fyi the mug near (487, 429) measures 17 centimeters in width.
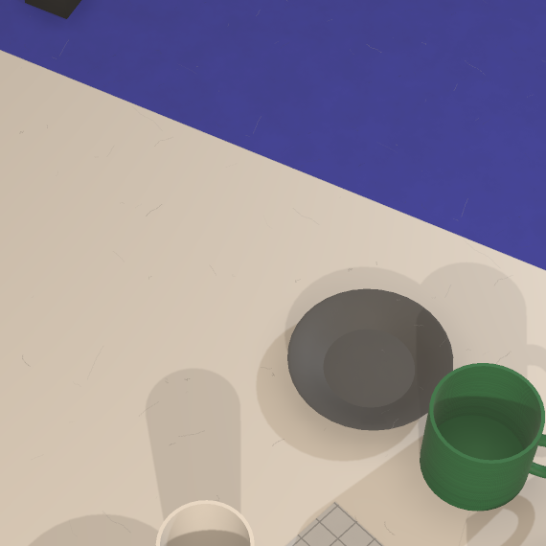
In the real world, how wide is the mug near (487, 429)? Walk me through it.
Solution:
Real span ≈ 17.0 cm (from the question)
There's nothing to calculate: the width is 17.0 cm.
